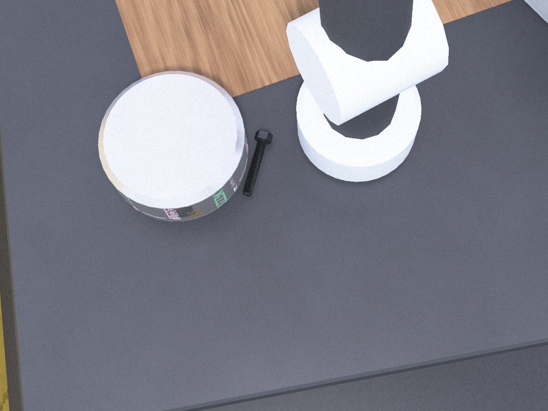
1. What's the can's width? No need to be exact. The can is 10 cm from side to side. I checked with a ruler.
It's 10 cm.
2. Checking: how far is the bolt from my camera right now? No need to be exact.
It's 58 cm away.
